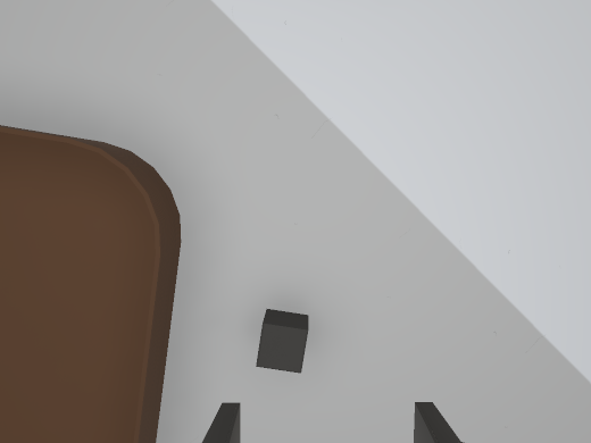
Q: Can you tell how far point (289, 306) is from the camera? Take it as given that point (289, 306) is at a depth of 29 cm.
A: 29 cm
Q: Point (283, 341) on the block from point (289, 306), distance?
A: 3.2 cm
